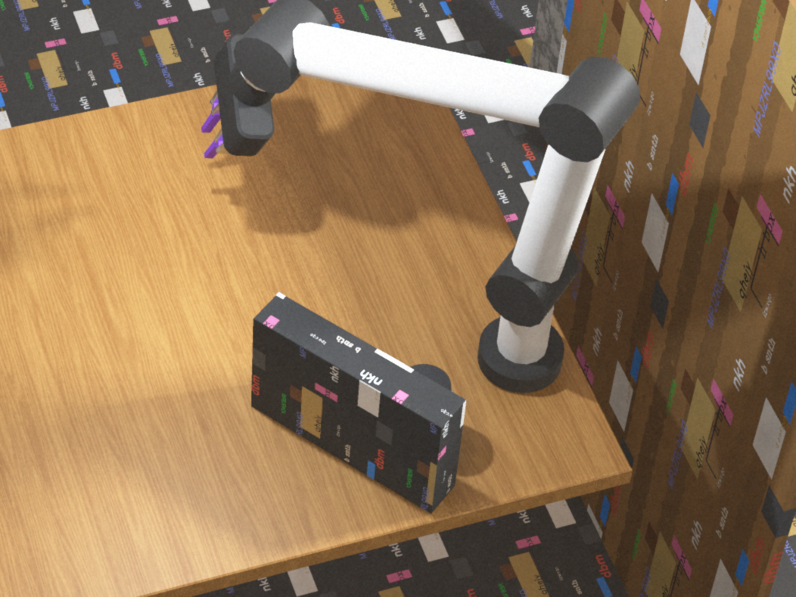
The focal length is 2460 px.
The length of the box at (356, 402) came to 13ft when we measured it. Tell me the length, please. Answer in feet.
About 1ft, going by the photo. Is 13ft a typo?
